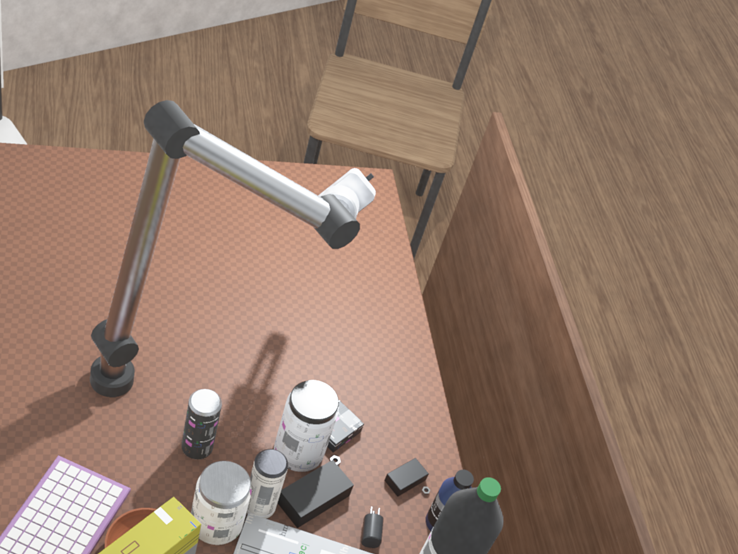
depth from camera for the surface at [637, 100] 435 cm.
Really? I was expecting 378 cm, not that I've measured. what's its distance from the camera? 435 cm.
